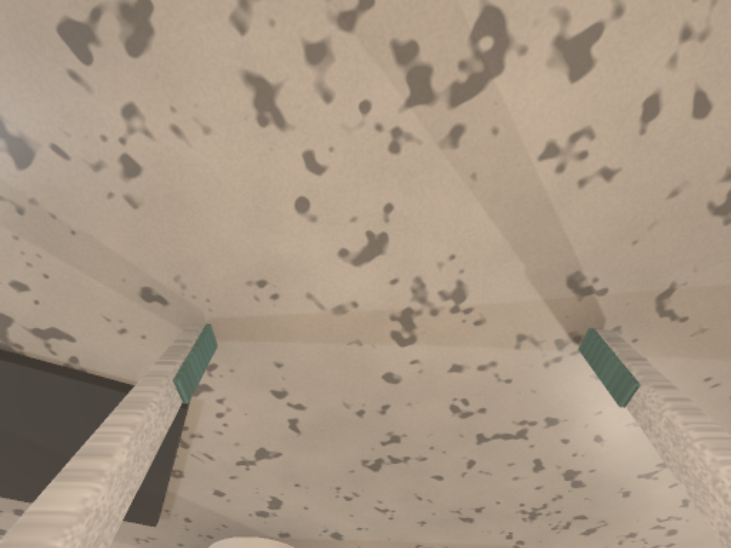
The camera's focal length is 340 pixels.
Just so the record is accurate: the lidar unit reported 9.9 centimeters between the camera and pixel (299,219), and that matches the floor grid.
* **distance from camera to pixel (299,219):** 9.9 centimeters.
